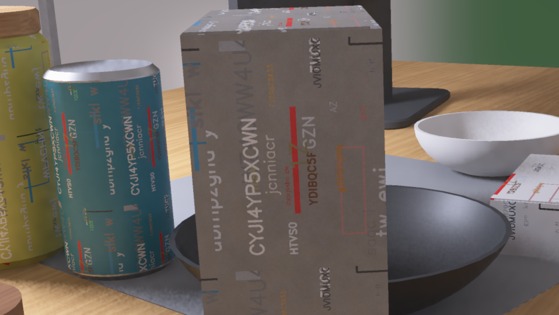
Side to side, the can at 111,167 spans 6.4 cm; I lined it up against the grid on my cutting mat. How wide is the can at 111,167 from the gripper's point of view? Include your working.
Actual span ≈ 6.4 cm, as given
So the width is 6.4 cm.
